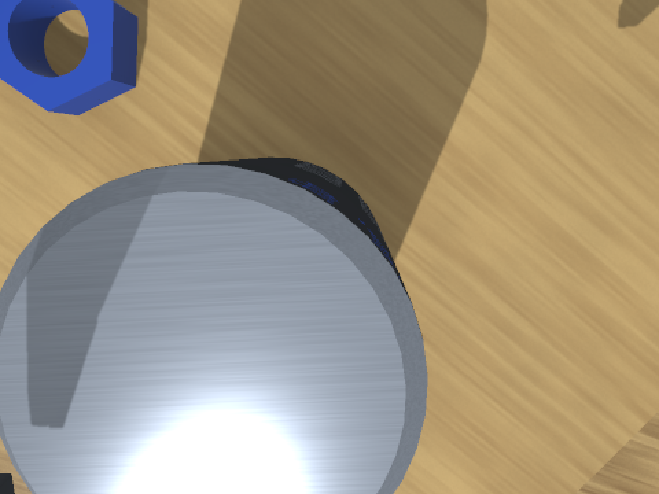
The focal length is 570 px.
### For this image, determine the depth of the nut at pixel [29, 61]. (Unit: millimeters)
178 mm

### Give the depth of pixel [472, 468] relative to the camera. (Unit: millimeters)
210 mm

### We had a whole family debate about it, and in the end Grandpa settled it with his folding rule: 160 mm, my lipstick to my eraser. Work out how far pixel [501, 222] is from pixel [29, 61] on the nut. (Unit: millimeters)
162 mm

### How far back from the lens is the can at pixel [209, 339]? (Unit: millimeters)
89 mm

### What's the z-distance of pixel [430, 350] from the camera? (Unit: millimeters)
203 mm

